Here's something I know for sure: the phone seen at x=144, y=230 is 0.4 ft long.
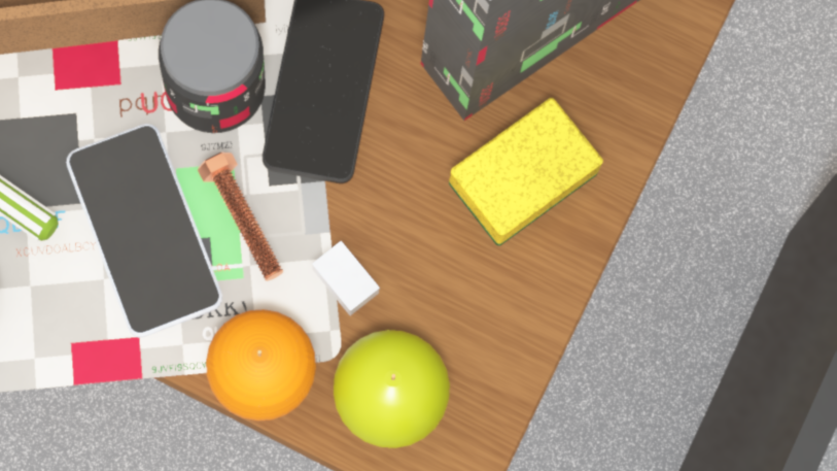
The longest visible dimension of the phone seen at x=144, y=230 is 0.4 ft.
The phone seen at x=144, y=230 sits 4.5 ft from the camera.
